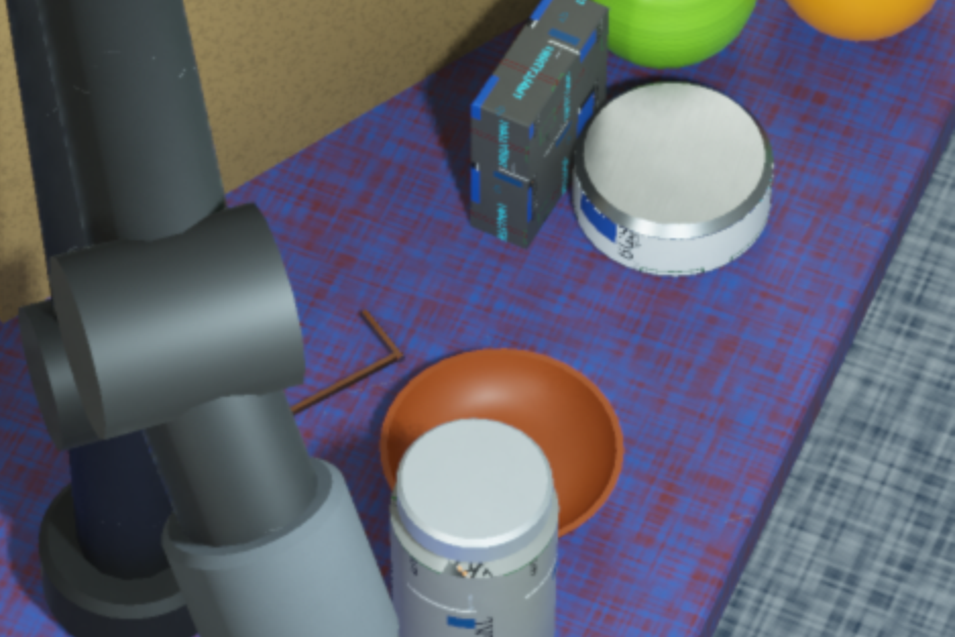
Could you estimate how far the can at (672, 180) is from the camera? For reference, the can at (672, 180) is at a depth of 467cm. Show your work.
Distance from the camera = 467.0 cm (from the question)
Answer: 467.0 cm
